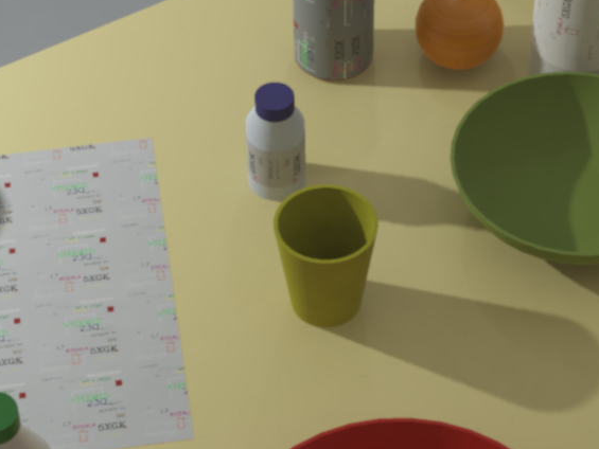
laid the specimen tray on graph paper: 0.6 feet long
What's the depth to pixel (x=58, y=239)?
4.8 feet.
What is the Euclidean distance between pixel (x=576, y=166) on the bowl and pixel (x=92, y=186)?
1.2 feet.
